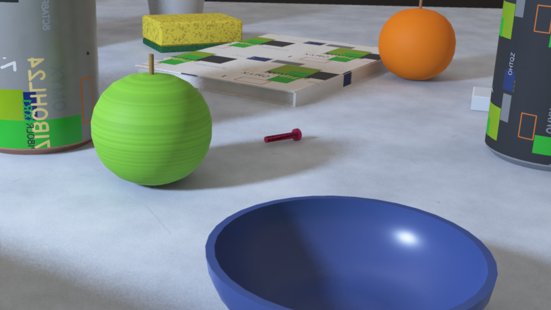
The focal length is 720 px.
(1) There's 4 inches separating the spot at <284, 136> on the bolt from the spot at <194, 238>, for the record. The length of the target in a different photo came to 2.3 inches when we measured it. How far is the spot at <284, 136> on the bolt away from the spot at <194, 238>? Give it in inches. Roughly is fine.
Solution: 4 inches
